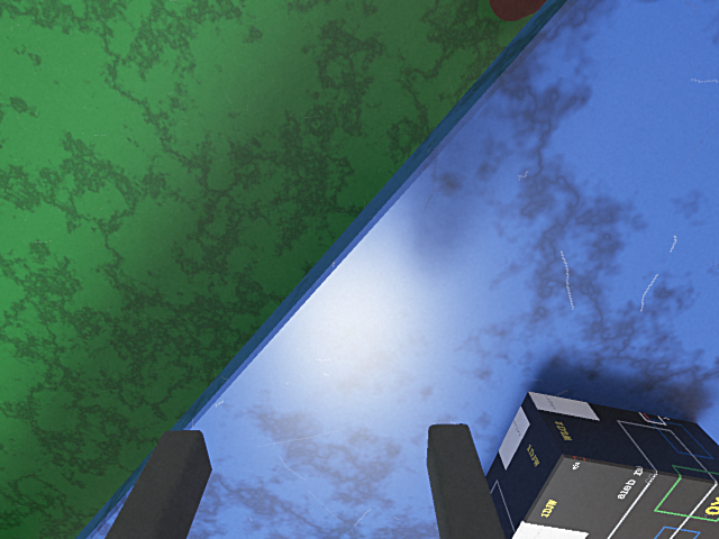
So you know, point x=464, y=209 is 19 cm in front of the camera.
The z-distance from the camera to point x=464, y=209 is 19 cm.
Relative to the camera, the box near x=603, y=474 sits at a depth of 20 cm.
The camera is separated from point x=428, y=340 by 22 cm.
